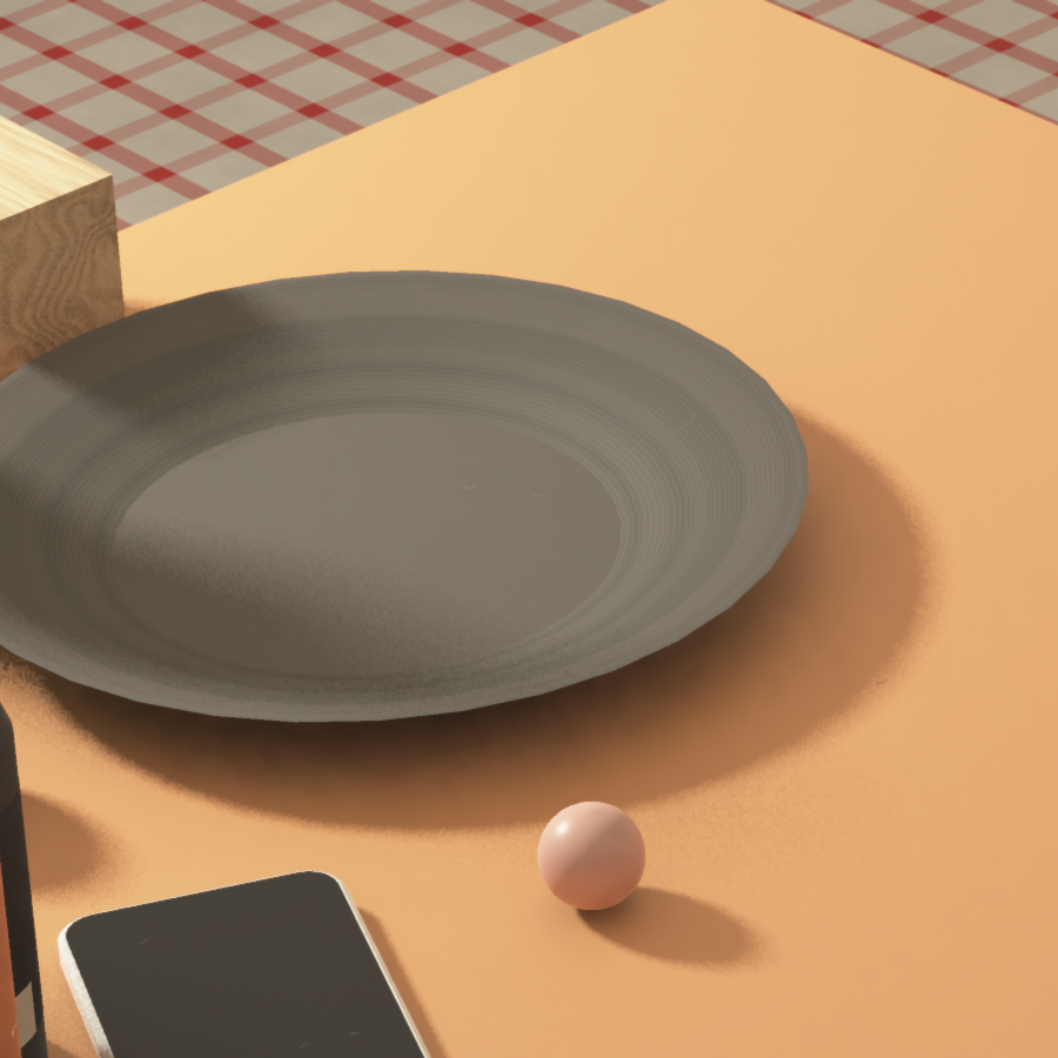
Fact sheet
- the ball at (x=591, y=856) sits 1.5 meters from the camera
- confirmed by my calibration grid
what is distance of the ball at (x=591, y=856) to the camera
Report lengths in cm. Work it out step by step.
Depth = 150.0 cm (given)
No estimate is needed, so the answer is 150.0 cm.
